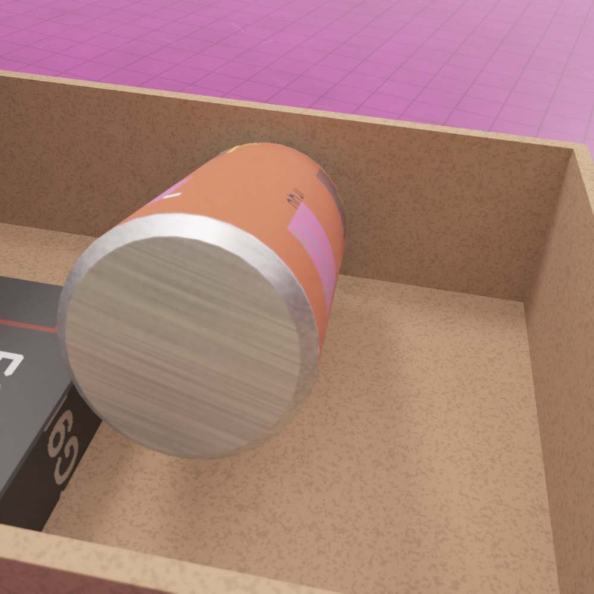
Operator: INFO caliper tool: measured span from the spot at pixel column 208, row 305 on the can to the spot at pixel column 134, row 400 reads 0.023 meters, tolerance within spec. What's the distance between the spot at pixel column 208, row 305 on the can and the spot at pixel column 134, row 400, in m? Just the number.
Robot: 0.023
